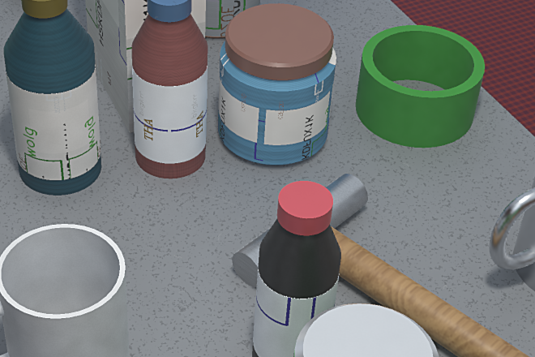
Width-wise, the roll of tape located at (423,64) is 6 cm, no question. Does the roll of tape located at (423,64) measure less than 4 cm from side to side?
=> no
